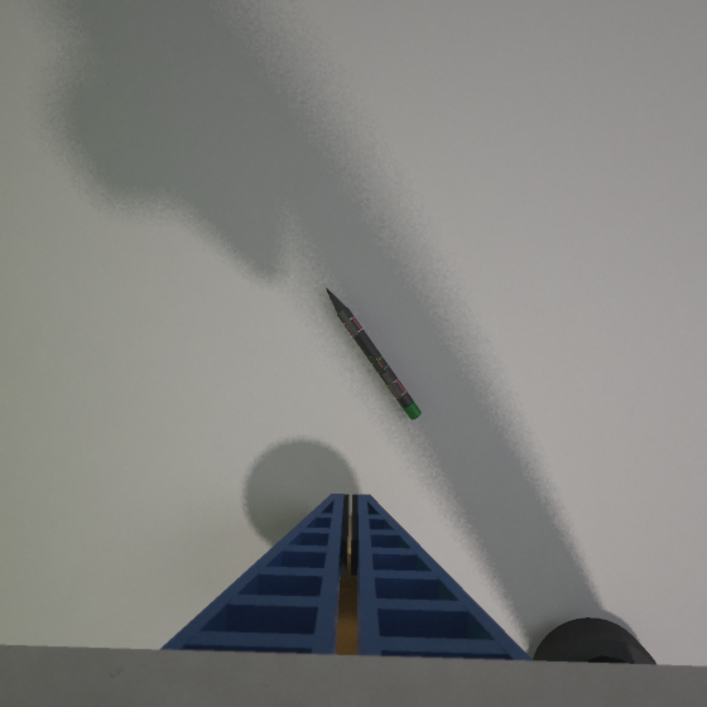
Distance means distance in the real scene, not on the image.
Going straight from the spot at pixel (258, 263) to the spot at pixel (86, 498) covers 22.5cm.
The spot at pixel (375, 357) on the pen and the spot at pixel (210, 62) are 25.5cm apart.
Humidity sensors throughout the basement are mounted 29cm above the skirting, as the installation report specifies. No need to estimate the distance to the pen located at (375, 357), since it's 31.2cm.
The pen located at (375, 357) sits 31.2cm from the camera.
